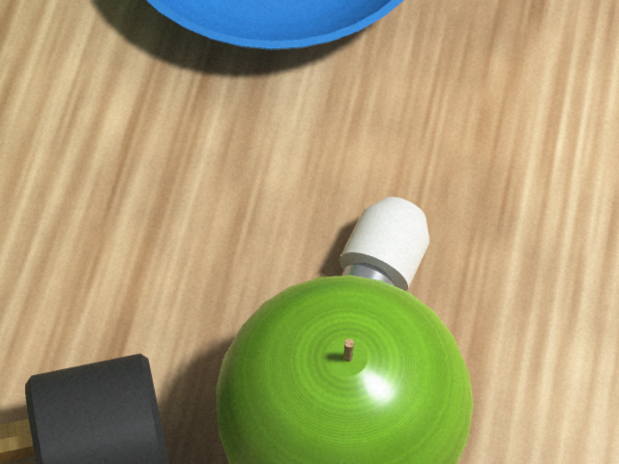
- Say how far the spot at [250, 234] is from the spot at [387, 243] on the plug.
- 5.2 cm
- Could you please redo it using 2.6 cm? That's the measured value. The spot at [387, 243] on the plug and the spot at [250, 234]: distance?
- 2.6 cm
